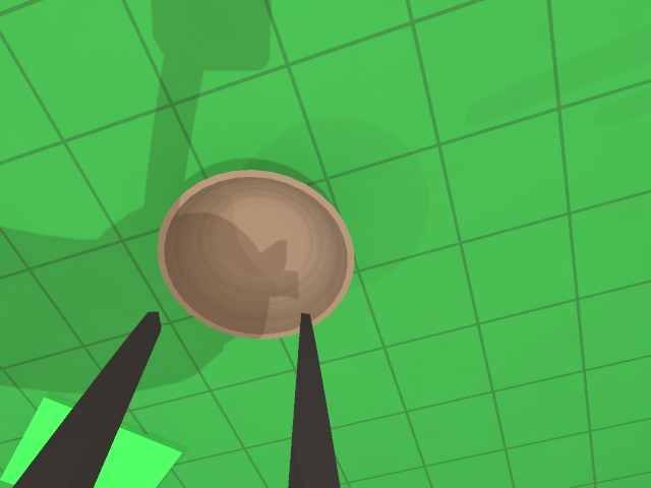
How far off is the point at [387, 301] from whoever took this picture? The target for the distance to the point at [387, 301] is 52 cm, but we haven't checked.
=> Roughly 26.6 cm.
